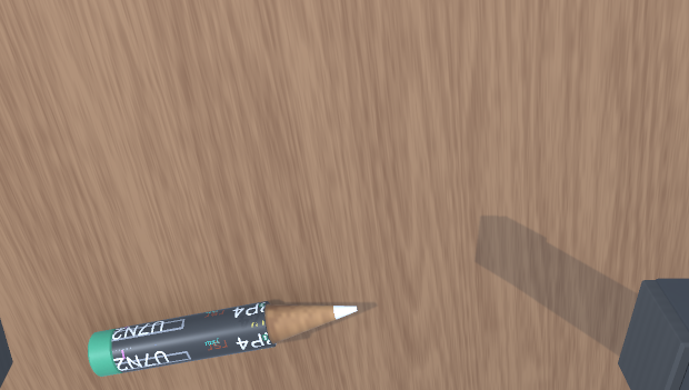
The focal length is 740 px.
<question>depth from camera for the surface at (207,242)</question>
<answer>28.5 centimeters</answer>
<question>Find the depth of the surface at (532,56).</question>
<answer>24.8 centimeters</answer>
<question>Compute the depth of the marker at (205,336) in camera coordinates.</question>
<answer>28.9 centimeters</answer>
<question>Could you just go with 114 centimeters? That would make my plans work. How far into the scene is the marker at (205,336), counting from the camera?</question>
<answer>28.9 centimeters</answer>
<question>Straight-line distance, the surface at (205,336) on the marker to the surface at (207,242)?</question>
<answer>3.7 centimeters</answer>
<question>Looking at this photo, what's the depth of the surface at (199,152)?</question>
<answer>26.5 centimeters</answer>
